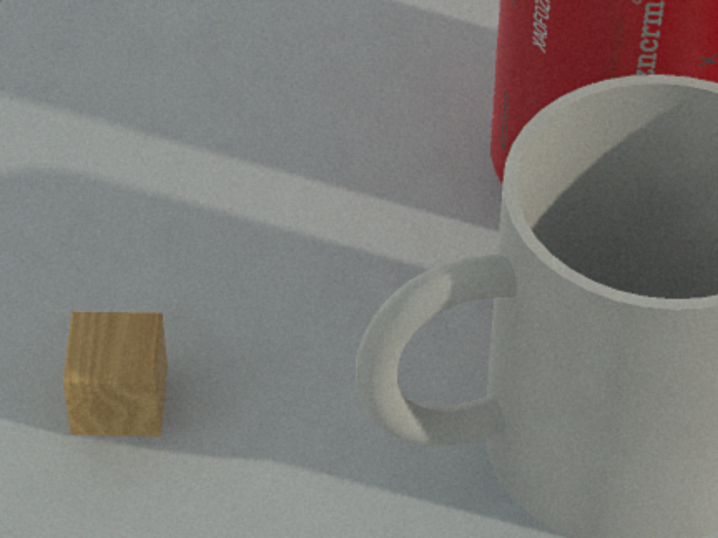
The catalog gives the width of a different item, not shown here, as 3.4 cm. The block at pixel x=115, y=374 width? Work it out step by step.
Distance ~ 57.8 cm
Opposite edges: (63, 374), (165, 374)
Size in the image = 165 - 63 = 102 px
Focal length ~ 2250 px
True size = distance * size in the image / focal length = 57.8 * 102 / 2250 = 2.6 cm
